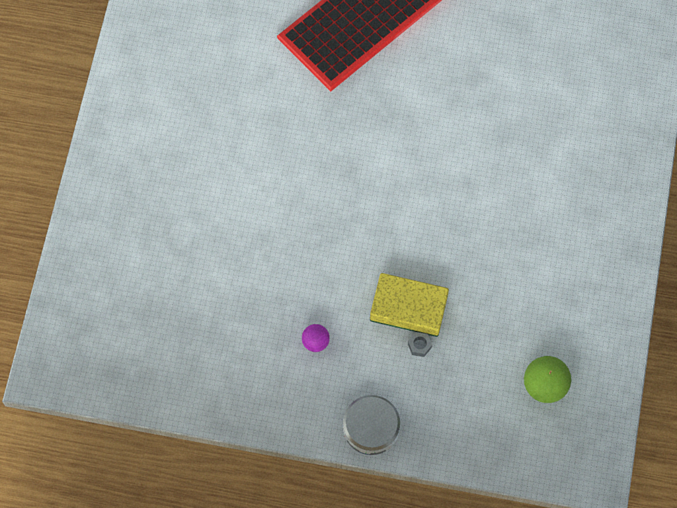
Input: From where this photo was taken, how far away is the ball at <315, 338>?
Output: Approximately 2.62 m.
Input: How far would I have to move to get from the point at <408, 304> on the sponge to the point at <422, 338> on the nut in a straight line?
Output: Approximately 0.06 m.
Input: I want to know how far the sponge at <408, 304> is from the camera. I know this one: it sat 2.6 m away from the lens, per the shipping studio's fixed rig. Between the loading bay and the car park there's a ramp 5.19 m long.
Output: 2.6 m.
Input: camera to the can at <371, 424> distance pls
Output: Approximately 2.53 m.
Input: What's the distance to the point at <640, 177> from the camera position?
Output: Approximately 2.71 m.
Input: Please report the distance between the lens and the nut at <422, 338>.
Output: Approximately 2.61 m.
